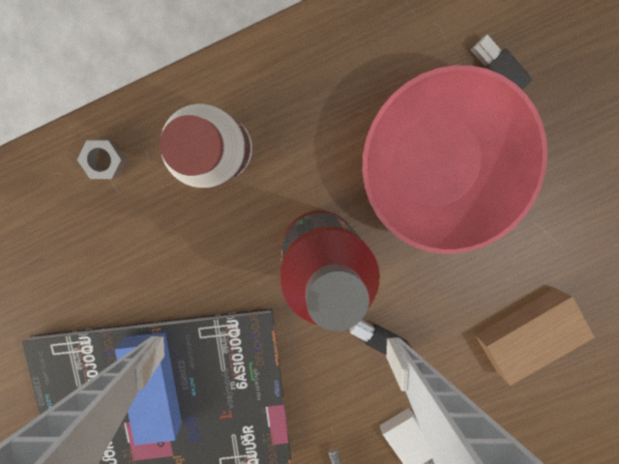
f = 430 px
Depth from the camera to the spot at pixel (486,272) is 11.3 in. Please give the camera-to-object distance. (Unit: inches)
11.3 in

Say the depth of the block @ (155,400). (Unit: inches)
10.3 in

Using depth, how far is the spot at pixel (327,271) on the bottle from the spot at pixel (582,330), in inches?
7.9 in

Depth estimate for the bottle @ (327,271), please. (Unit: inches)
7 in

